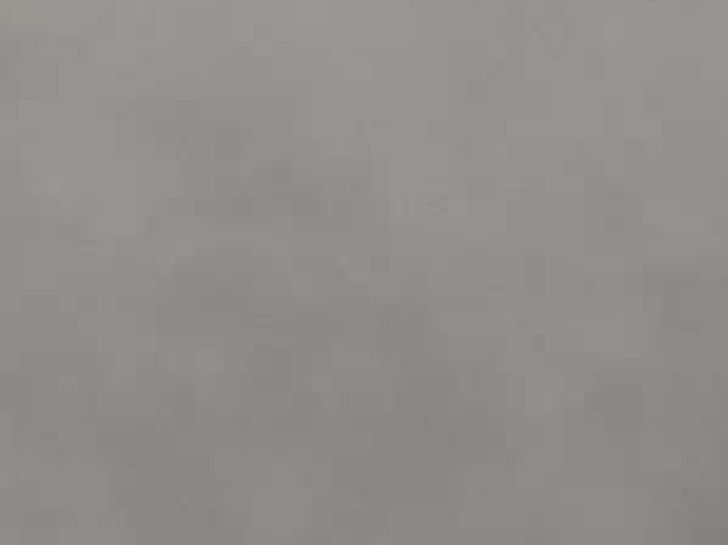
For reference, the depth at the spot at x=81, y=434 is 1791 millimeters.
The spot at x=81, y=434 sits 1791 millimeters from the camera.
